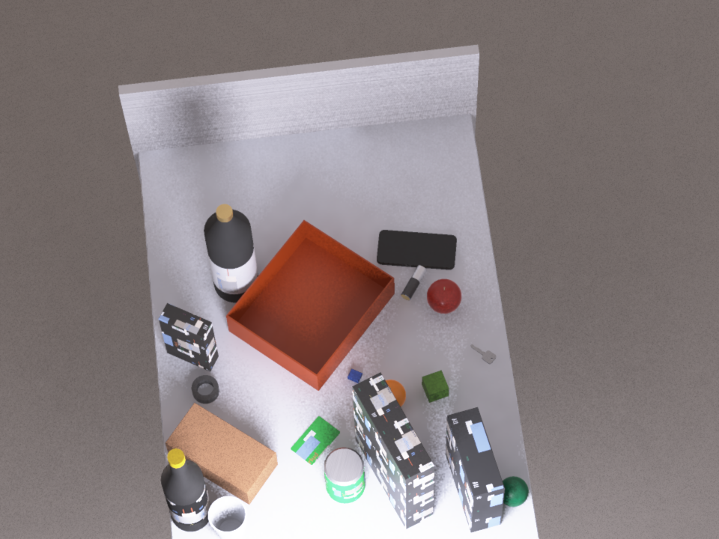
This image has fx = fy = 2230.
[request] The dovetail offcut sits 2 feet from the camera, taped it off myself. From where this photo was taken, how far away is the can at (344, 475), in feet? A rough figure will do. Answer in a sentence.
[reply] The can at (344, 475) sits about 13 feet away.
